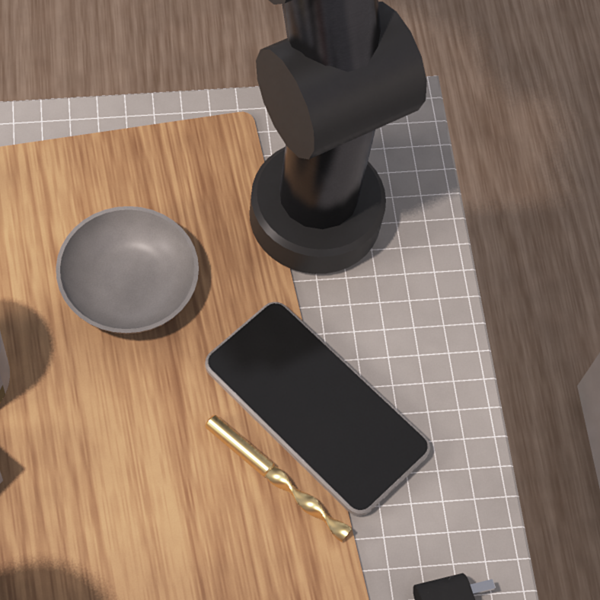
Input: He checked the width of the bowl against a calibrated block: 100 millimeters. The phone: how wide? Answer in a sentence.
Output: Measured across, the phone comes to 77 millimeters.
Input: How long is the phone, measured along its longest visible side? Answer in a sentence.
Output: The overall length of the phone works out to 158 millimeters.
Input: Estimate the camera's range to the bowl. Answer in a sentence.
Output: The z-distance from the camera to the bowl is 1029 millimeters.
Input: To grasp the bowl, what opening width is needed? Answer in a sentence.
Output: The span of the bowl from edge to edge is 100 millimeters.
